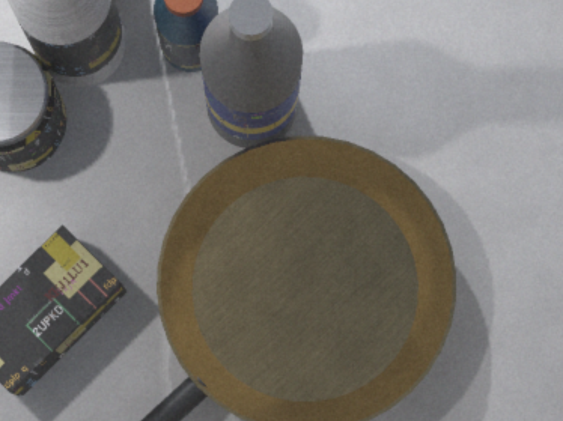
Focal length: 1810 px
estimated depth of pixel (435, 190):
1.5 metres
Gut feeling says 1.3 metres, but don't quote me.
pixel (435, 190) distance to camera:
1.5 metres
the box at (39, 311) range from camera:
1.4 metres
